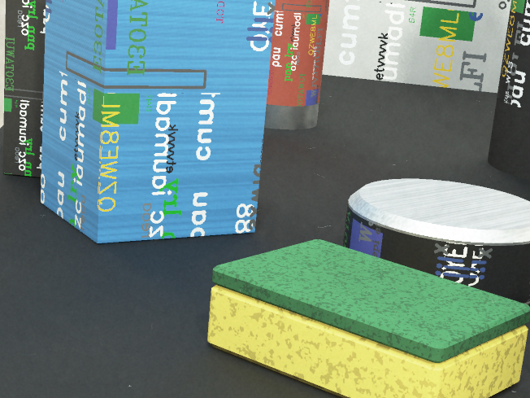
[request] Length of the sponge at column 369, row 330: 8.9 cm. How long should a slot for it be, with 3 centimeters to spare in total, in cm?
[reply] 11.9
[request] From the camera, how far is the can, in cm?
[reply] 39.4
